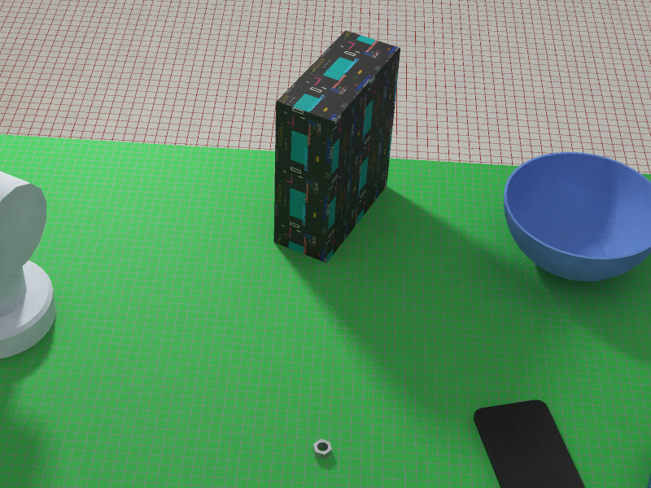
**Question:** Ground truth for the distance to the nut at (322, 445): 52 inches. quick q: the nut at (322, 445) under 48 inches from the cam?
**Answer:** no

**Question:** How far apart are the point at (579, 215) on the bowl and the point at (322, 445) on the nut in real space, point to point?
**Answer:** 21 inches

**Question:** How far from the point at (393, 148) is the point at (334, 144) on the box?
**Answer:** 68 inches

